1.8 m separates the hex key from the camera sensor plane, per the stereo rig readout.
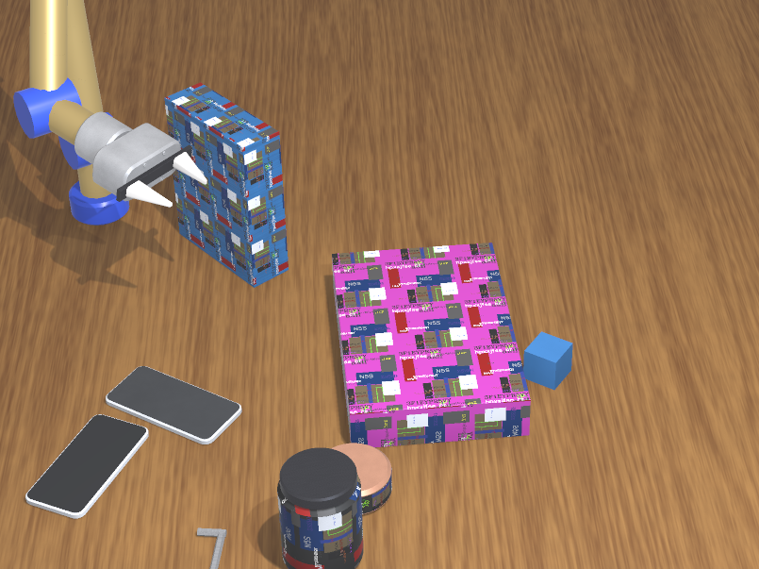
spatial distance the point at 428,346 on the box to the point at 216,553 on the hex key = 0.4 m
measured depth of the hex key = 1.8 m
